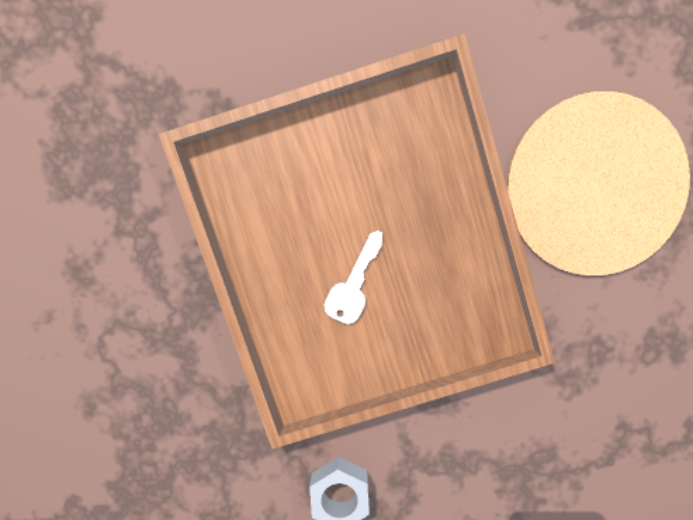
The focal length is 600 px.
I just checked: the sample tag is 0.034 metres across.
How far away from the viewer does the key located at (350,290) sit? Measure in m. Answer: 0.324 metres from the camera.
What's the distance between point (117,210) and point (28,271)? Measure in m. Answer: My estimate is 0.061 metres.
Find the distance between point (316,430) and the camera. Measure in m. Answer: 0.322 metres.
